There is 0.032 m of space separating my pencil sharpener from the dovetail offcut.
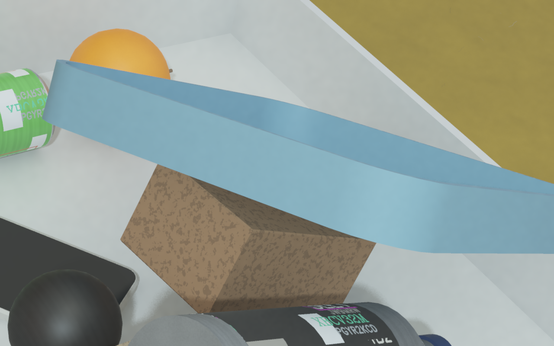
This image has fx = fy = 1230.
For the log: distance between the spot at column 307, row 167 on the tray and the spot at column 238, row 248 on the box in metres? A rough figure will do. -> 0.08 m
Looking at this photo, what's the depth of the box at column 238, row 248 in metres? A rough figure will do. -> 0.59 m
